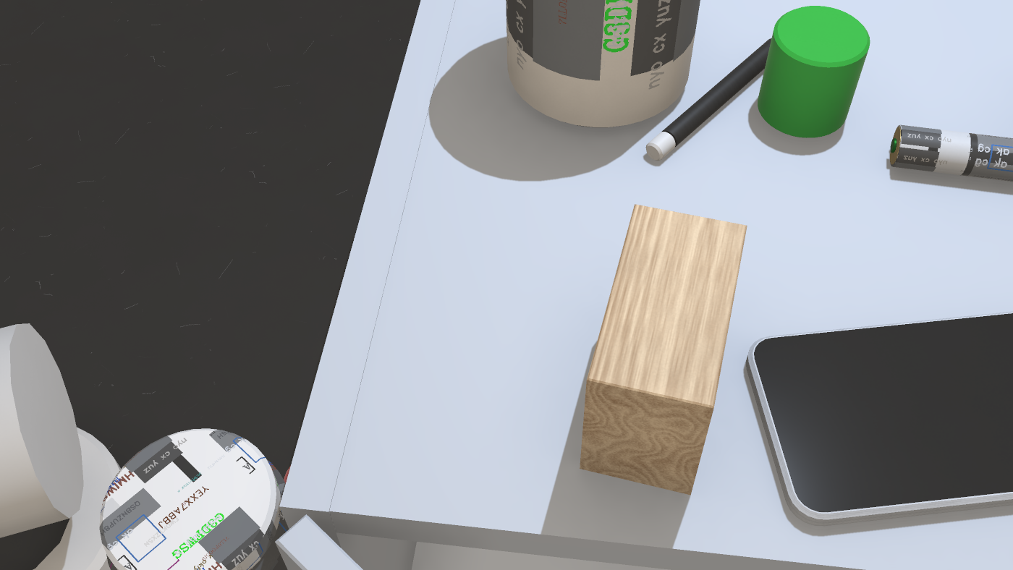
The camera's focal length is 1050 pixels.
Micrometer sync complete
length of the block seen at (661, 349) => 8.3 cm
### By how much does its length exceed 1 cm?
7.3 cm

